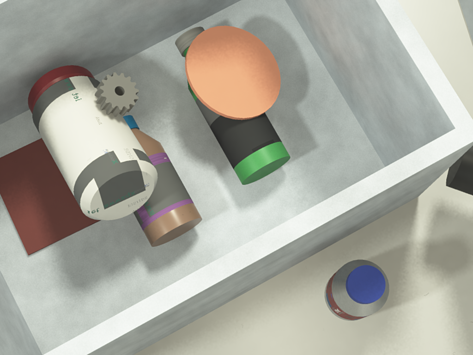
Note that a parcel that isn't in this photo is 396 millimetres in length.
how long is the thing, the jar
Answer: 141 millimetres
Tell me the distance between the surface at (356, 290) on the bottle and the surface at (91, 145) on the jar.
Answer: 240 millimetres
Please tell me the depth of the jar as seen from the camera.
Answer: 727 millimetres
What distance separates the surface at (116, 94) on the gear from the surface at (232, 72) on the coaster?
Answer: 117 millimetres
